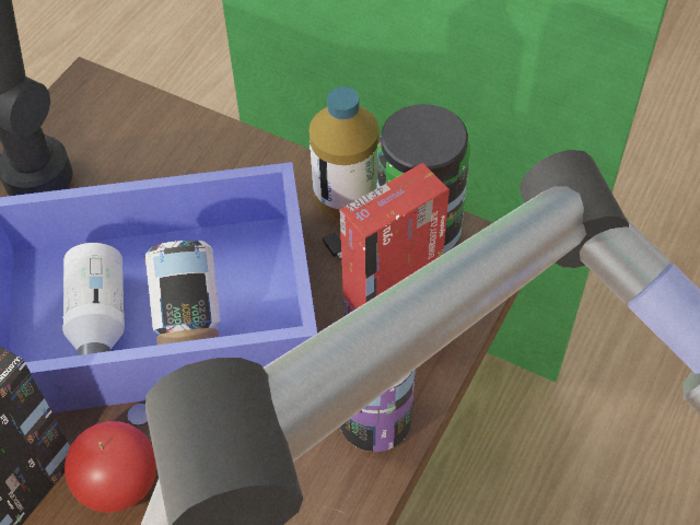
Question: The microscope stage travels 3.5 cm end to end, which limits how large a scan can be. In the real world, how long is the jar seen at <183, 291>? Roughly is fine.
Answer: 9 cm

